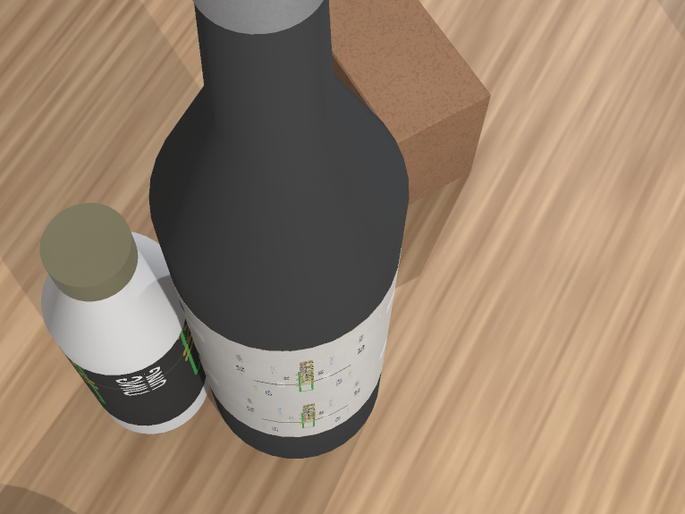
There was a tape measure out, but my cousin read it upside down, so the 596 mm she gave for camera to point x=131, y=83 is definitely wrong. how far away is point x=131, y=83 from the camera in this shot 535 mm.
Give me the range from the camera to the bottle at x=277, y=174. 256 mm.
